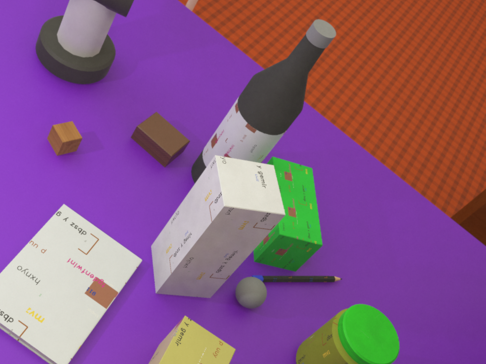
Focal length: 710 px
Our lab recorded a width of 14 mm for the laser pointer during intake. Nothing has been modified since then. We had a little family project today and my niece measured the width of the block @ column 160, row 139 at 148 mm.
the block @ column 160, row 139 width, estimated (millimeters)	148
